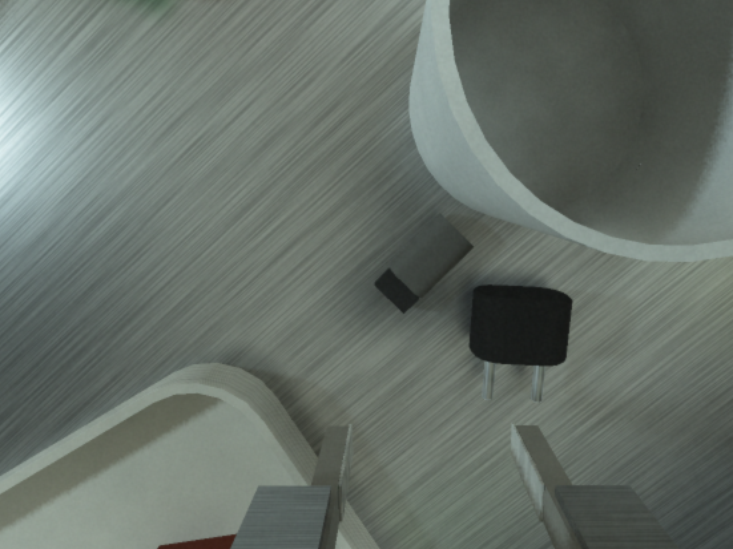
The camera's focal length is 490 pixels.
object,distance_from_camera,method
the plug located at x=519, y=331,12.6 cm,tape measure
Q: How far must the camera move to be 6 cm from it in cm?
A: 6.6 cm.
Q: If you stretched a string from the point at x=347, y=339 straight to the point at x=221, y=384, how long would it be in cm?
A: 3.8 cm.
